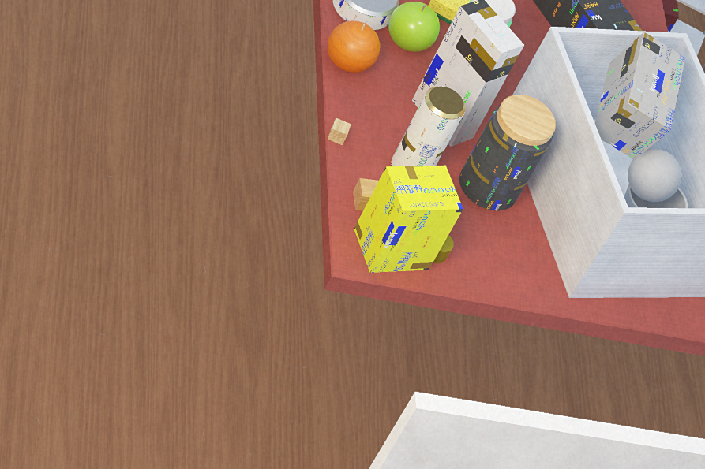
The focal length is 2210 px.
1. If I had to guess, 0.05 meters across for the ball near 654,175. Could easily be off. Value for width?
~0.07 meters
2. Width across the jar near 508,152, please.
~0.08 meters
